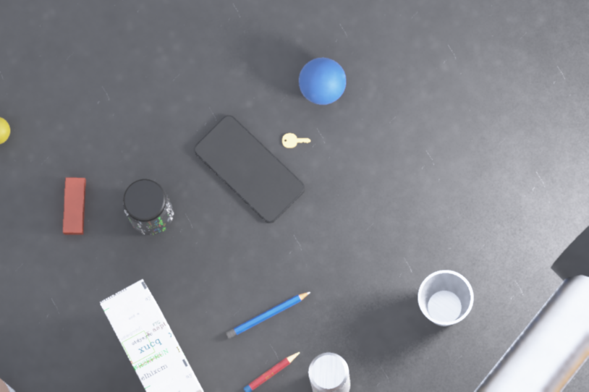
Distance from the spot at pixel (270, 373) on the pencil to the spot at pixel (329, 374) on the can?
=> approximately 0.5 ft
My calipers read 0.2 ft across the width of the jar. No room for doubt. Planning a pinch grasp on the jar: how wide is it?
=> 0.2 ft
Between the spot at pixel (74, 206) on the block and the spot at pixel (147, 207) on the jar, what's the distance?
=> approximately 0.5 ft
